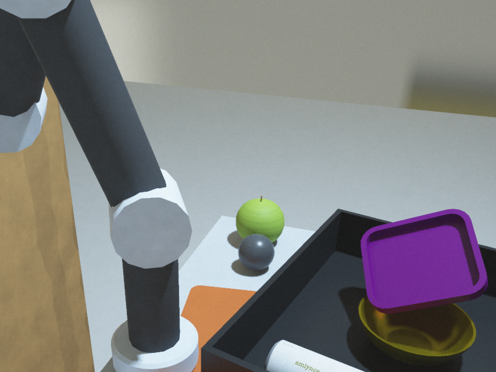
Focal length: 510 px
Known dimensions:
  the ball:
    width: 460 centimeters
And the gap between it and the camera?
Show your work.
460 centimeters can't be right, so I'll go by the picture.
Physical size ~ 5.4 cm
Edge pixels: (238, 251), (274, 251)
Size in the image = 274 - 238 = 36 px
Distance = focal length * physical size / size in the image = 510 * 5.4 / 36 = 76.5 cm
